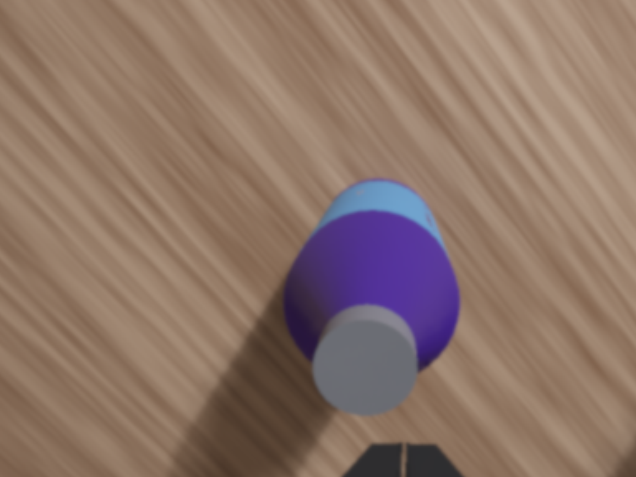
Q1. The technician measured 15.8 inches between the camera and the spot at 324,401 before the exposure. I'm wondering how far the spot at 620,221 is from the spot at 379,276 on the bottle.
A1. 8.9 inches

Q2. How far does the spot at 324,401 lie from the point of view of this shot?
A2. 15.8 inches

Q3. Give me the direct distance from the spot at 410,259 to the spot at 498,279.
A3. 6.9 inches

